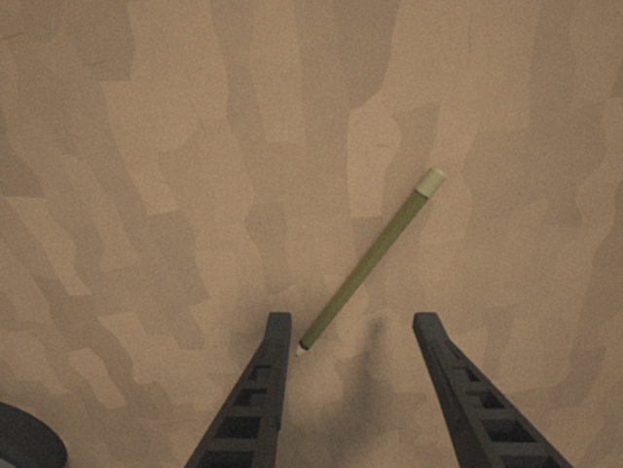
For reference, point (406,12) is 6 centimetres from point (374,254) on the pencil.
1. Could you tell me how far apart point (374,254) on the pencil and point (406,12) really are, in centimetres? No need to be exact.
6 centimetres
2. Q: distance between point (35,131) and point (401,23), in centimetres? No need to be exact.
10 centimetres
